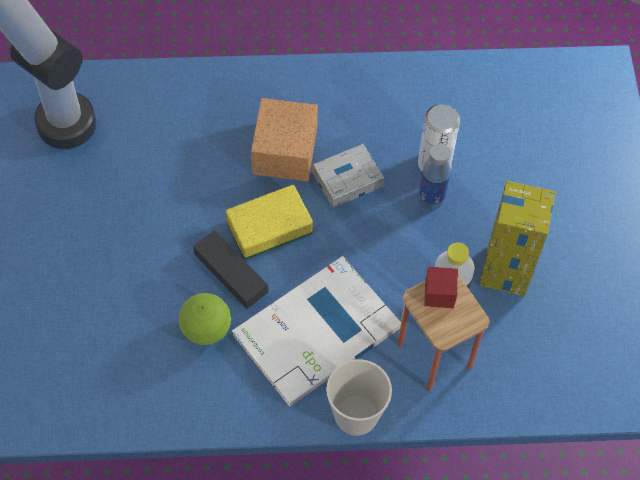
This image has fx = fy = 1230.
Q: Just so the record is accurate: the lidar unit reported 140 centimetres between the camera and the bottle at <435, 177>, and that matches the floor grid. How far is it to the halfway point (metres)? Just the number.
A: 0.7
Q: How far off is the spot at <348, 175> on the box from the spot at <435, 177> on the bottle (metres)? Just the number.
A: 0.11
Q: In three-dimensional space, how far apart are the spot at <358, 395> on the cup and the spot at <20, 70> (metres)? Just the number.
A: 0.61
